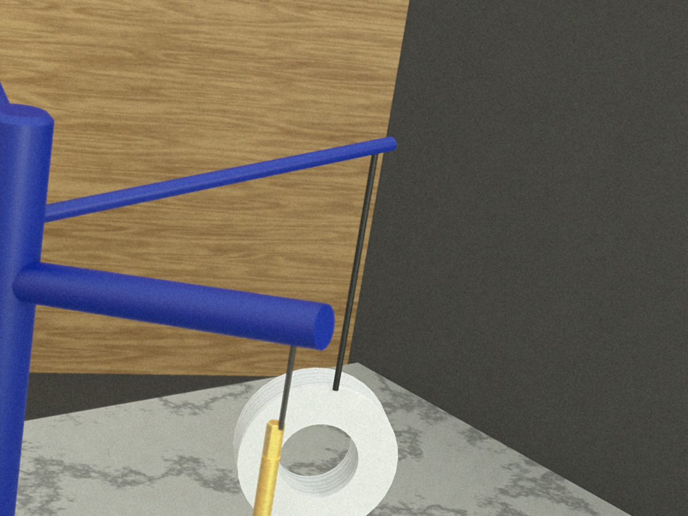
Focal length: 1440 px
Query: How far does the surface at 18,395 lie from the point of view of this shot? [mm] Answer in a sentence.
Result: The range from the camera to the surface at 18,395 is 430 millimetres.
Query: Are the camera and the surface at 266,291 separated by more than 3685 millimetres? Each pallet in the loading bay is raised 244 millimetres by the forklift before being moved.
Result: nope
